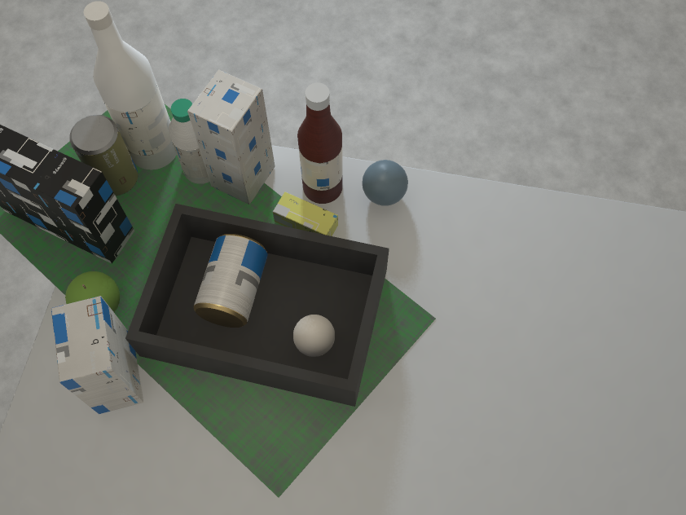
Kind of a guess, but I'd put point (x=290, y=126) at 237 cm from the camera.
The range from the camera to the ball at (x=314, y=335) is 100 cm.
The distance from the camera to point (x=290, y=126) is 217 cm.
